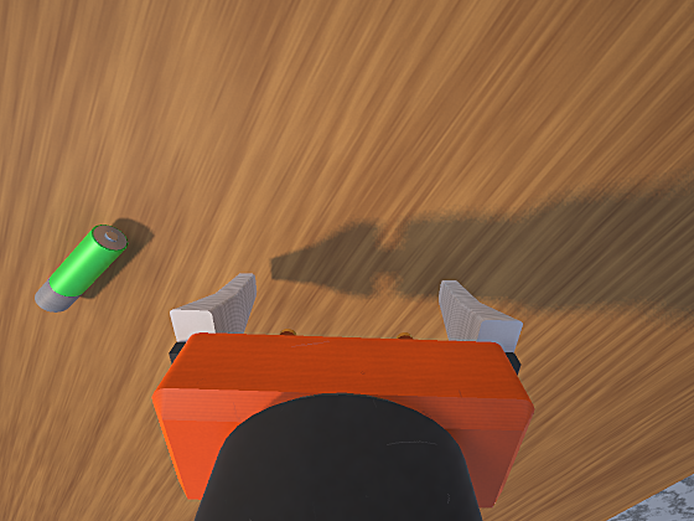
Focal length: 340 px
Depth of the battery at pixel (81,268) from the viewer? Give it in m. 0.146 m.
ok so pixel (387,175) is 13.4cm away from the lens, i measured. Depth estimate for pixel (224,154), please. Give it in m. 0.132 m.
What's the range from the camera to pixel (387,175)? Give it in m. 0.134 m.
